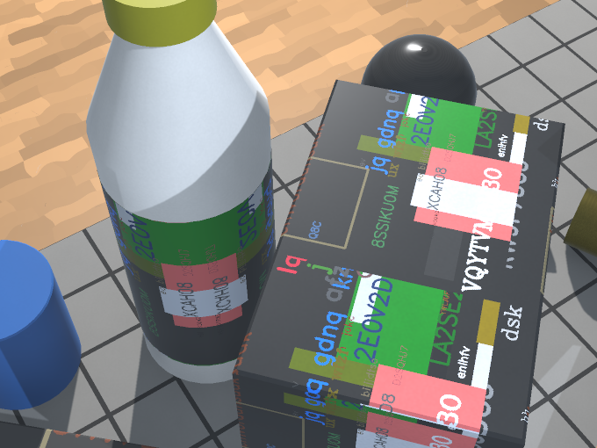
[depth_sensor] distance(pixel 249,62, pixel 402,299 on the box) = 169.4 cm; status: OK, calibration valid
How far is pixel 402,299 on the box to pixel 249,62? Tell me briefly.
169.4 cm
